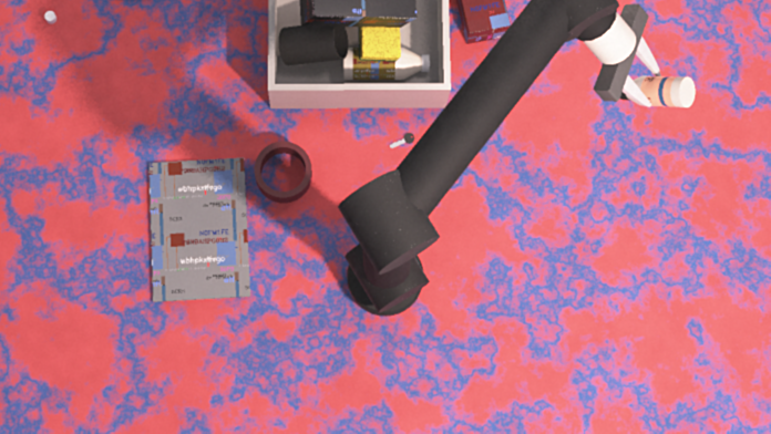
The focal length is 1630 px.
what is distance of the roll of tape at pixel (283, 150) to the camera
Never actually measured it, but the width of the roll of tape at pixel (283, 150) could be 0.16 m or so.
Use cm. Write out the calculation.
True span ≈ 9.8 cm
Opposite edges: (255, 172), (311, 172)
Apparent span = 311 - 255 = 56 px
Distance = focal length · true span / apparent span = 1630 · 9.8 / 56 = 285.3 cm
